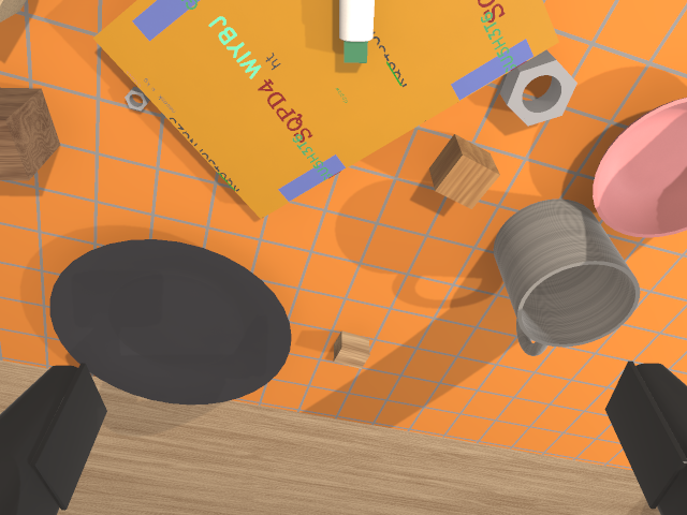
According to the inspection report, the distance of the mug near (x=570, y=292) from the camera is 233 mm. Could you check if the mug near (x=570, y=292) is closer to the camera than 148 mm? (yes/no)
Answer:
no
